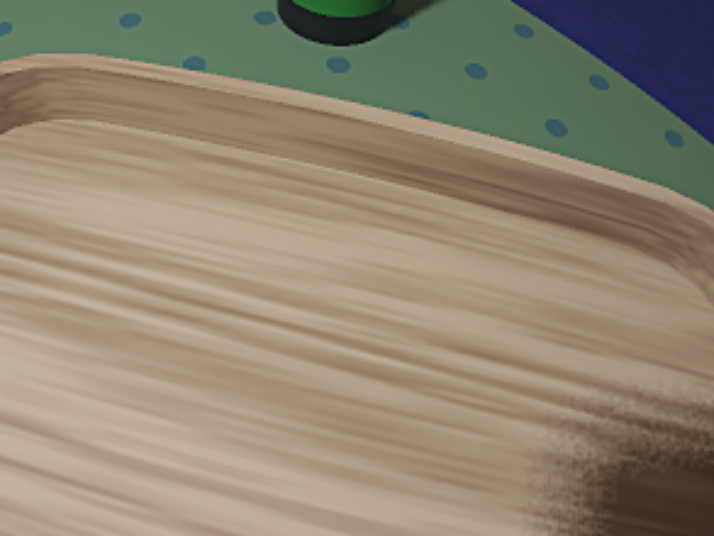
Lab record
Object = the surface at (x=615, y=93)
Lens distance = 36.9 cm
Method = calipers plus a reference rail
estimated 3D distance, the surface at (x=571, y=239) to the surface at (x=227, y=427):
16.6 cm
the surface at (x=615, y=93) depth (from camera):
36.9 cm
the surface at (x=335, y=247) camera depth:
29.3 cm
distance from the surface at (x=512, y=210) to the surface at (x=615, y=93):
11.4 cm
